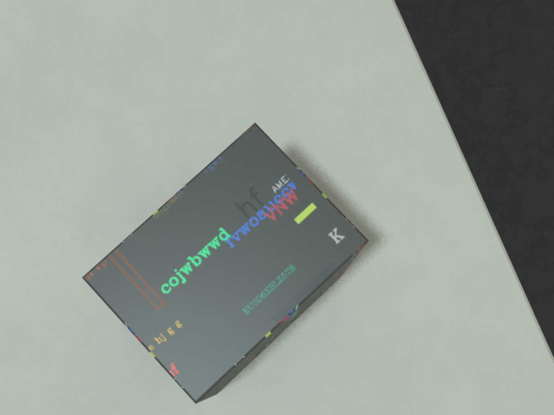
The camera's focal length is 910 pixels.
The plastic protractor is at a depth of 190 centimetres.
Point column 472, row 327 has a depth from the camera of 50.7 centimetres.
